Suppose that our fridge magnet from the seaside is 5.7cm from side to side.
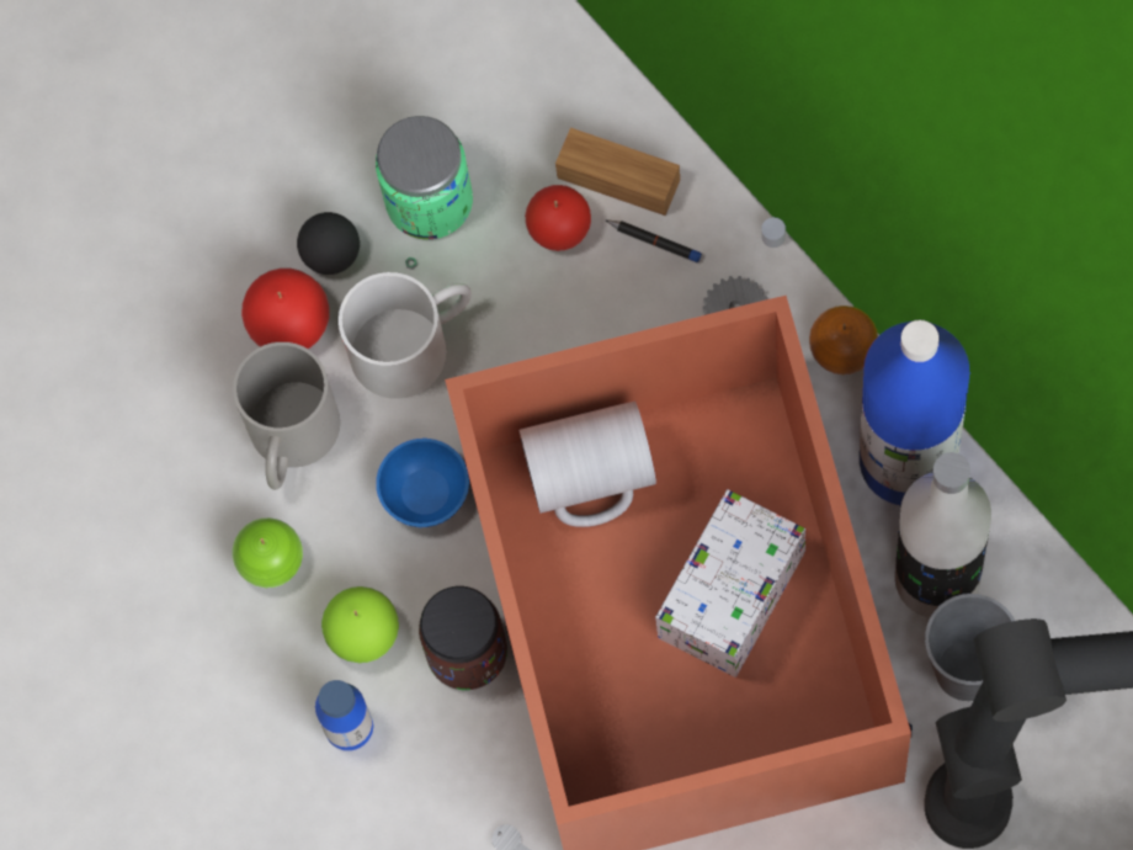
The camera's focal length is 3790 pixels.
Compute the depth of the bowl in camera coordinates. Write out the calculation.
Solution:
Real size ≈ 8.1 cm
Opposite edges: (376, 482), (468, 482)
Apparent size = 468 − 376 = 92 px
Depth = focal length × real size / apparent size = 3790 × 8.1 / 92 = 333.7 cm
